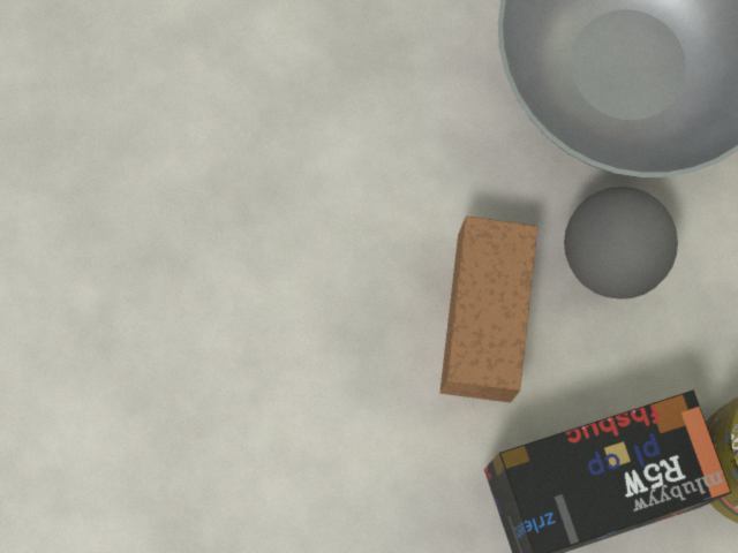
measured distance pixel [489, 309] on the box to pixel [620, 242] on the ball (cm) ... 8
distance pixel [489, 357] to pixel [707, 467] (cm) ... 14
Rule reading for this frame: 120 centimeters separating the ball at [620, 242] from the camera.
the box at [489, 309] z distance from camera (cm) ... 121
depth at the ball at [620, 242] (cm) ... 120
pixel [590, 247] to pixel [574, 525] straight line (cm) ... 17
